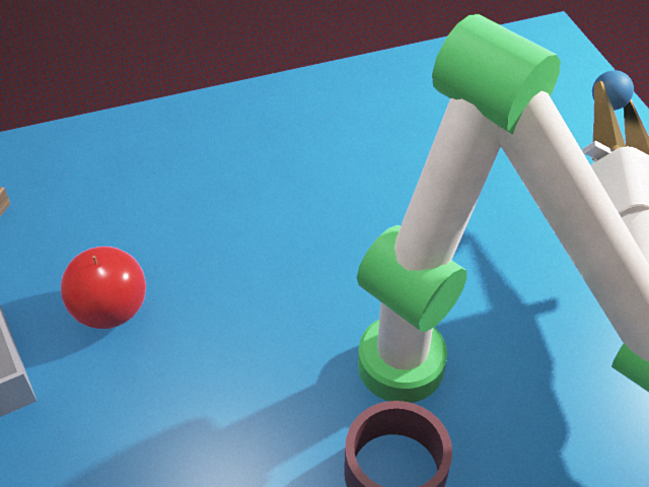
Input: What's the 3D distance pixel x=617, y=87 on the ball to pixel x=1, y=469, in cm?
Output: 68 centimeters.
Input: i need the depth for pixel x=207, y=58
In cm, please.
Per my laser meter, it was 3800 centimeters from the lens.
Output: About 213 centimeters, going by the photo. Is 3800 centimeters a typo?
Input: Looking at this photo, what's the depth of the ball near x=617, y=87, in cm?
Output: 86 centimeters.
